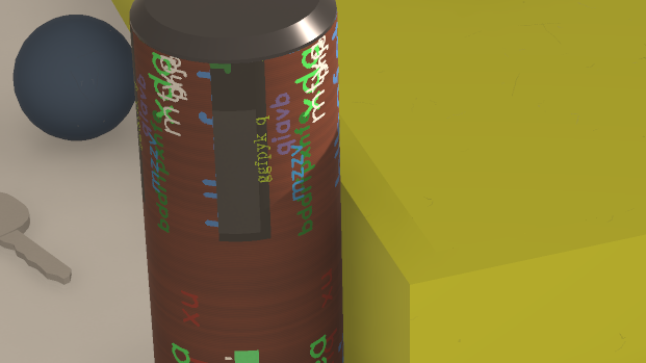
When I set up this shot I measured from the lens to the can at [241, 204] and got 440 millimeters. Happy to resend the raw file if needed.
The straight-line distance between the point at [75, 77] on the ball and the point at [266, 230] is 139 millimeters.
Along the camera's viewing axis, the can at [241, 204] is 440 millimeters out.
